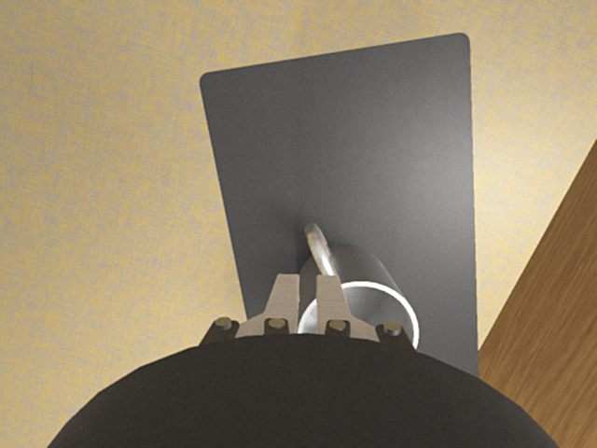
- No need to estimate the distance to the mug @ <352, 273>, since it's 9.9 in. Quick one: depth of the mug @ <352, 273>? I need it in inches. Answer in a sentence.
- The z-distance from the camera to the mug @ <352, 273> is 9.9 in.
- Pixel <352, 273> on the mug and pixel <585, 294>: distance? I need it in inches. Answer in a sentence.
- The distance from pixel <352, 273> on the mug to pixel <585, 294> is 24.7 in.
